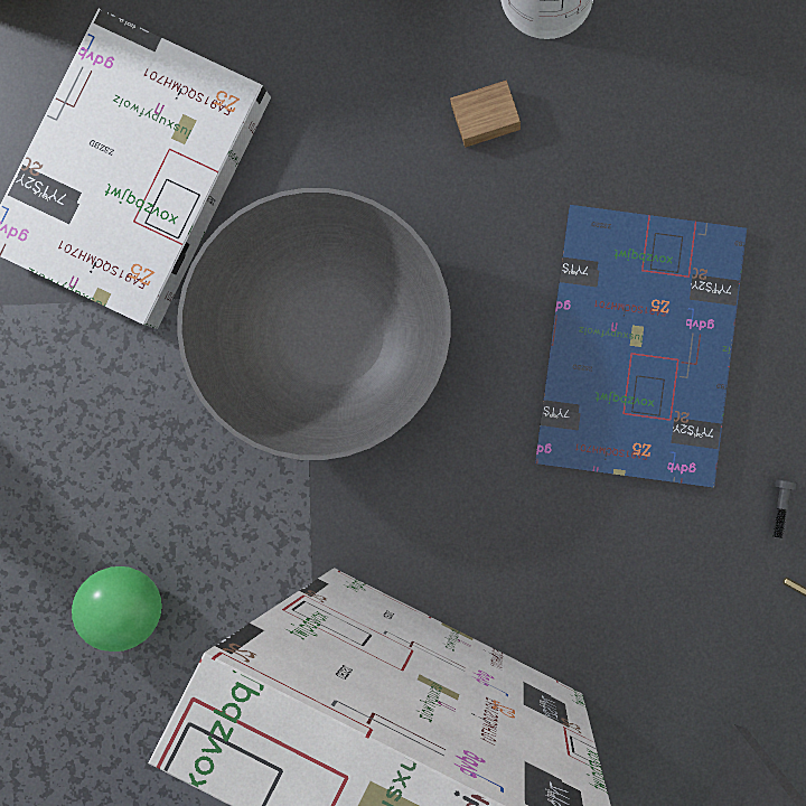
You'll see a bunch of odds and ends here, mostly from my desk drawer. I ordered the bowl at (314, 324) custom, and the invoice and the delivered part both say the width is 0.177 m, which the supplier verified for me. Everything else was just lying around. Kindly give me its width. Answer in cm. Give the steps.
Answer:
Real size ≈ 17.7 cm (from the question)
So the width is 17.7 cm.
